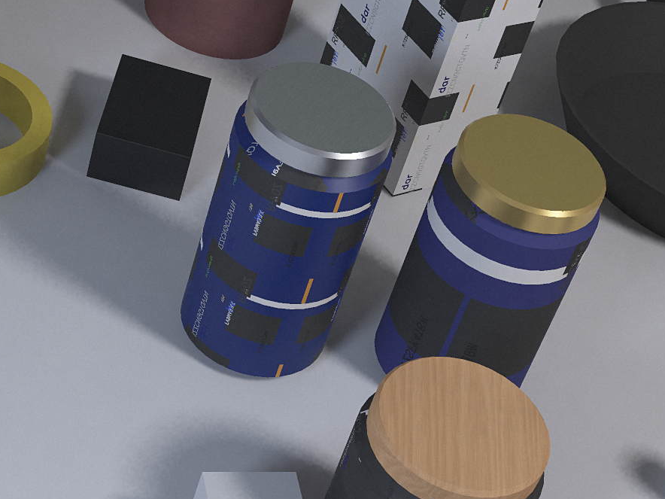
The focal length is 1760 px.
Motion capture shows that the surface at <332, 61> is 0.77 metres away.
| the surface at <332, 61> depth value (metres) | 0.77 |
